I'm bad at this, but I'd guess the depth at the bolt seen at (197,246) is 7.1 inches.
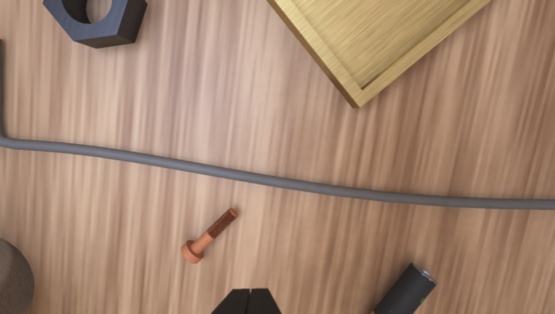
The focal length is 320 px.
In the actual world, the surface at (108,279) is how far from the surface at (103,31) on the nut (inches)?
4.8
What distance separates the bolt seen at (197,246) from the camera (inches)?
6.1
